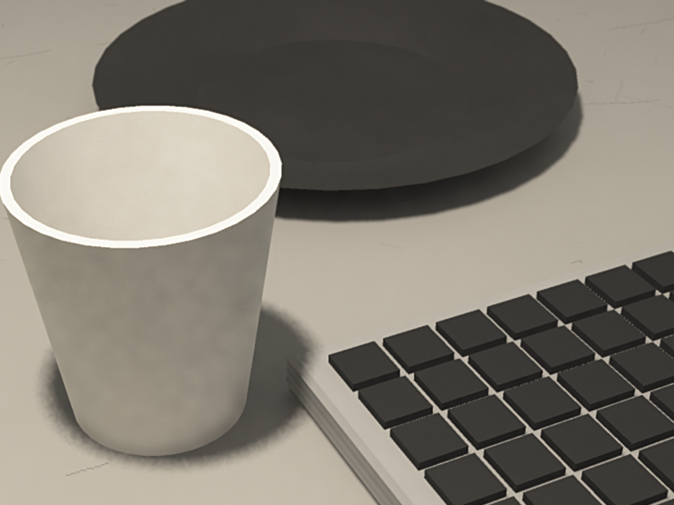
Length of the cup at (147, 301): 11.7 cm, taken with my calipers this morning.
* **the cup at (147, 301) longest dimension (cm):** 11.7
